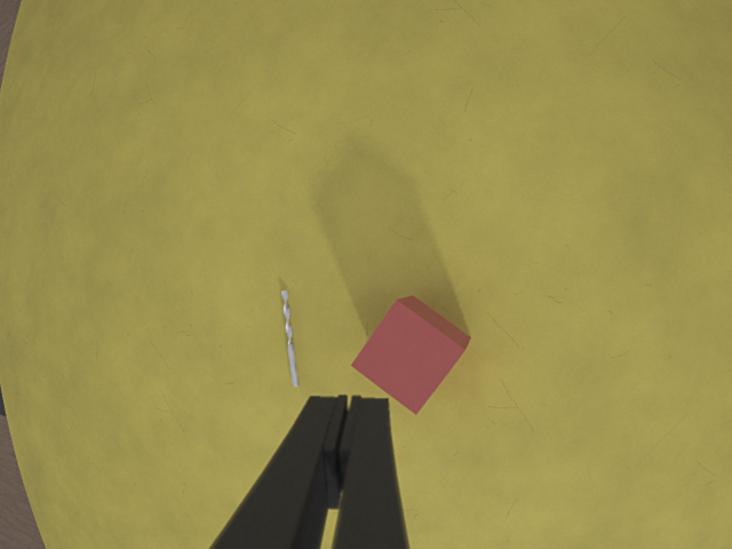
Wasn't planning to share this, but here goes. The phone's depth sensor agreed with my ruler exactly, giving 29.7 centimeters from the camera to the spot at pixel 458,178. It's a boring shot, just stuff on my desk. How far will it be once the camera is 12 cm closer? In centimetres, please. 17.7 cm
